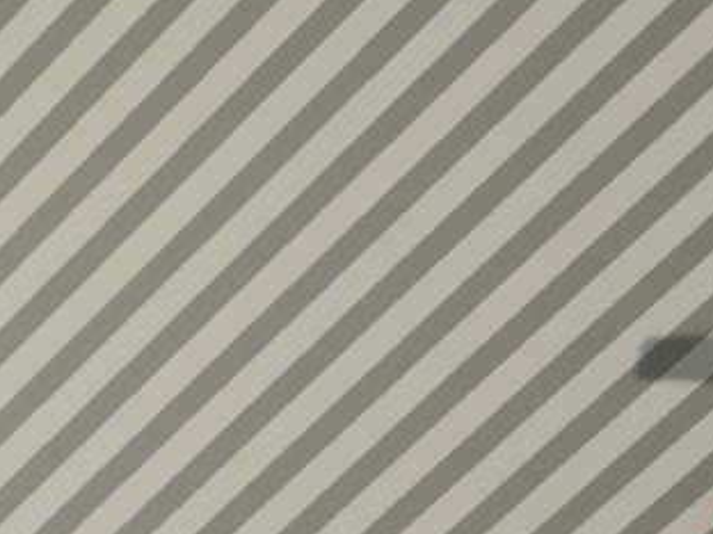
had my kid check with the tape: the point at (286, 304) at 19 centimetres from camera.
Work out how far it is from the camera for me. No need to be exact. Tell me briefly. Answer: 19 centimetres, as you mentioned.
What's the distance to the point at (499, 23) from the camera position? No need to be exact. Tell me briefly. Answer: That's 17 centimetres.
